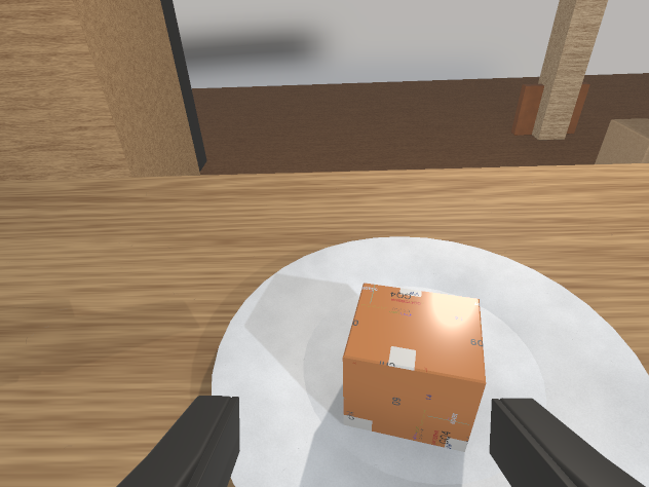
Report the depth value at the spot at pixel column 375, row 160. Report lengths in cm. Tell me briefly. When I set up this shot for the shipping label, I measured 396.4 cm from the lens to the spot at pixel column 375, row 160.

Depth: 396.4 cm.

